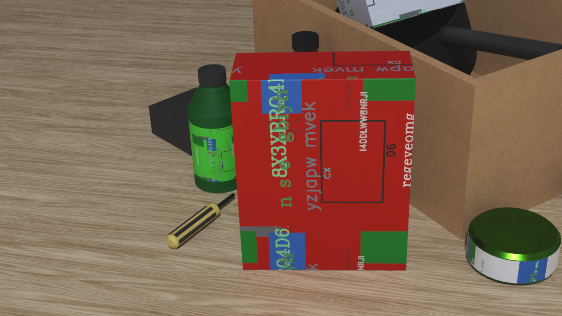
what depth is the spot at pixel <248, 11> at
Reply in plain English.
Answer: 1424 millimeters or so.
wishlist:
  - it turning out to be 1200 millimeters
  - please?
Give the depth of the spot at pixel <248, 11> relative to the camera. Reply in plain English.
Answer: It's about 1424 millimeters away.
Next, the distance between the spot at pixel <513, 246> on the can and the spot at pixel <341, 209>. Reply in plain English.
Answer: 161 millimeters
